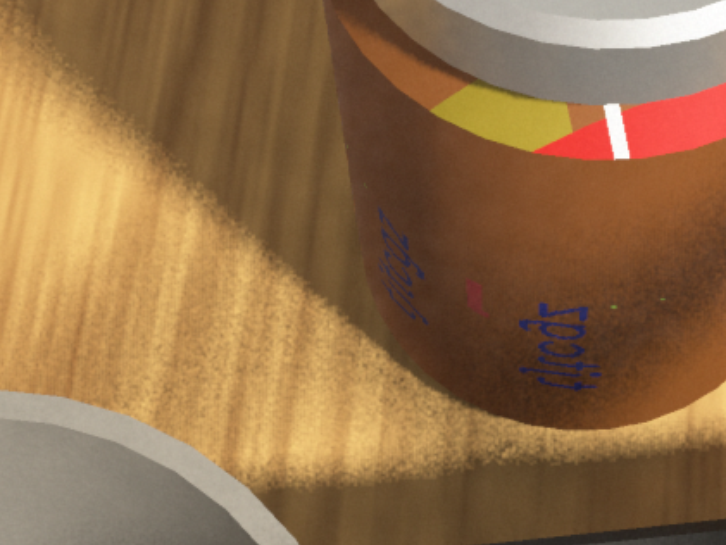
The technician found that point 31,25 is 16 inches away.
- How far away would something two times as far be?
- It works out to 32 inches.
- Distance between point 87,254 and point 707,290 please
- Straight line: 5.1 inches.
